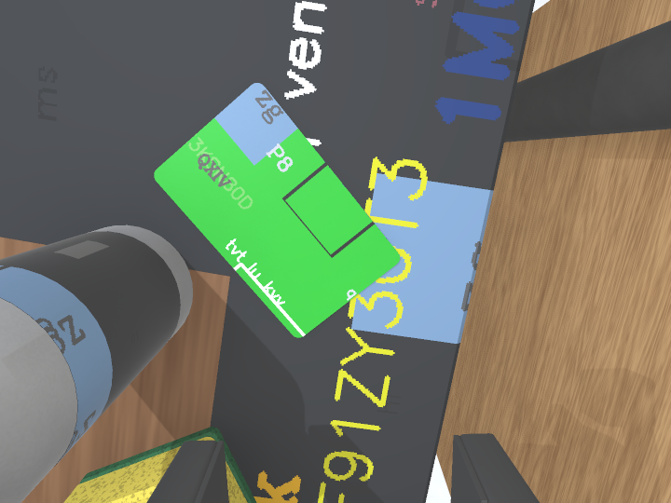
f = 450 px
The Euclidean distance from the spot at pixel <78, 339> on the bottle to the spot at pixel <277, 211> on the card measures 3.4 inches.
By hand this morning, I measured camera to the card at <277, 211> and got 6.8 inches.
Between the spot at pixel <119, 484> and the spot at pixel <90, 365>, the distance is 3.9 inches.
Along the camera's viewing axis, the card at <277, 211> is 6.8 inches out.
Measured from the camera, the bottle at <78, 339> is 4.1 inches away.
